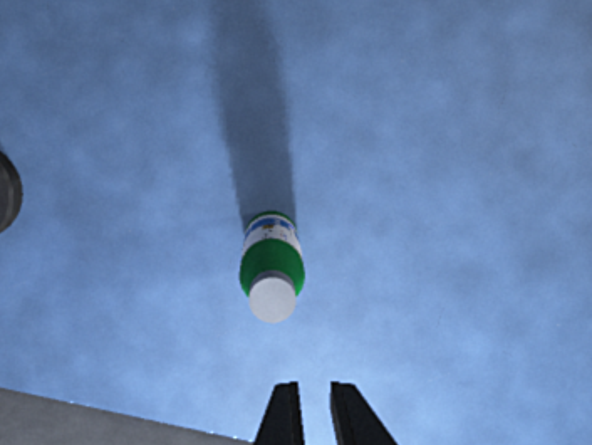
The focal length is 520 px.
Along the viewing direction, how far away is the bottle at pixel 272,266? about 0.352 metres
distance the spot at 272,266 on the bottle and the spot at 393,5 about 0.242 metres
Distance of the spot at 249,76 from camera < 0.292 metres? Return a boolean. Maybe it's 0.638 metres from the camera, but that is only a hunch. false
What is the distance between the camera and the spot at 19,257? about 0.461 metres
